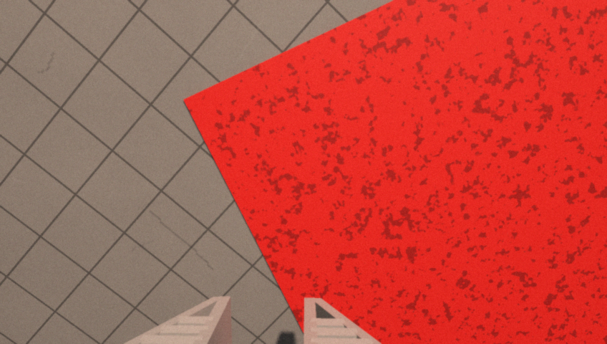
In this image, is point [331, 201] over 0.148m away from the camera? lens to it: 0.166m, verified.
Yep
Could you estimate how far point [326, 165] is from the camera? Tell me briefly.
0.163m from the camera.
